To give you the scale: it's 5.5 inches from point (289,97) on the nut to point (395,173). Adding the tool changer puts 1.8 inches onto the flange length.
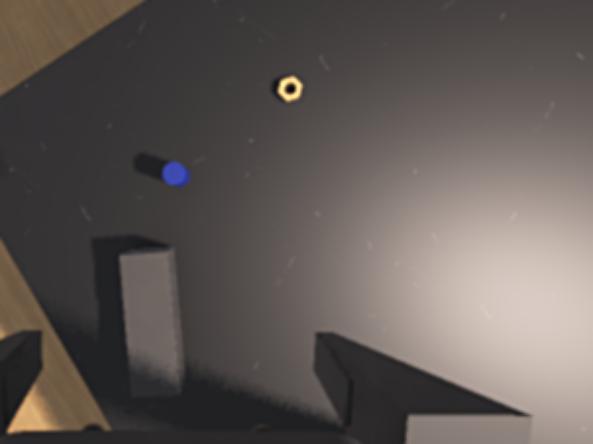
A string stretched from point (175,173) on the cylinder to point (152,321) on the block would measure 5.9 inches.
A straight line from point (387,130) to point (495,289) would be 7.9 inches long.
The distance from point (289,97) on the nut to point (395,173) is 5.5 inches.
